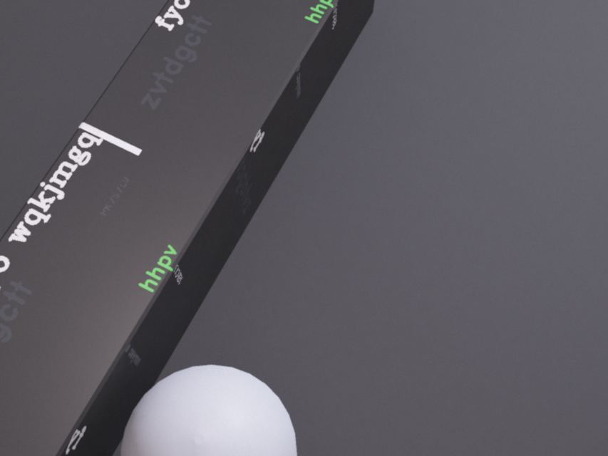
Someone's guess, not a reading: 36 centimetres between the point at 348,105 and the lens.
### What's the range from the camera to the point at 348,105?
Approximately 27.2 centimetres

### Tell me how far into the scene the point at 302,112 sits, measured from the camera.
Approximately 25.7 centimetres

